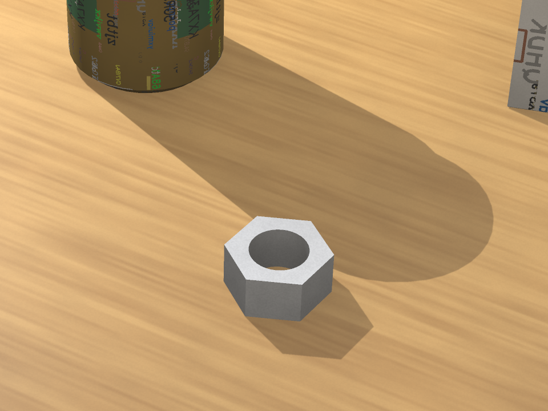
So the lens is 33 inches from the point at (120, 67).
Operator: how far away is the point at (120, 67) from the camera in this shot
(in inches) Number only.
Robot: 33
